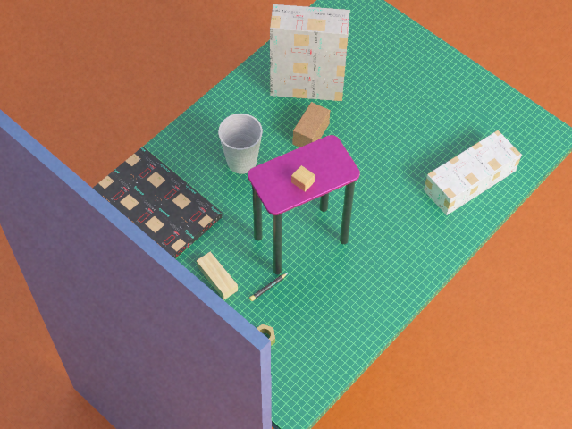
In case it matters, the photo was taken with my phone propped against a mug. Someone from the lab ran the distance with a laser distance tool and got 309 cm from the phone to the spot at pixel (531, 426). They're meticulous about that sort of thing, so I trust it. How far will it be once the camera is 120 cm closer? 189 cm
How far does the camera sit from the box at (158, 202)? roughly 244 cm
